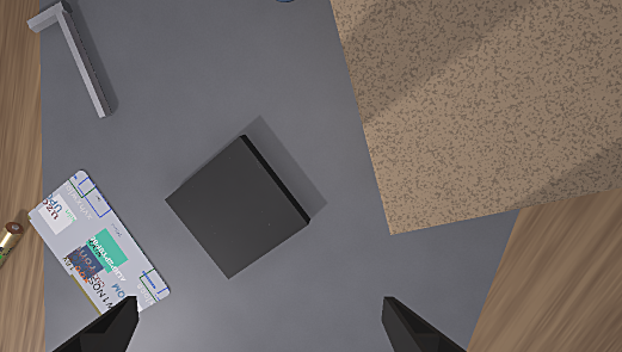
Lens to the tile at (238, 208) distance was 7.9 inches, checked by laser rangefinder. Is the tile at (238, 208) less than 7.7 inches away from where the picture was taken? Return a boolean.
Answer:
false
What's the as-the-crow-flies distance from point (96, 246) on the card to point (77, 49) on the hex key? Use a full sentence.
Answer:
The segment joining point (96, 246) on the card and point (77, 49) on the hex key has a length of 4.4 inches.
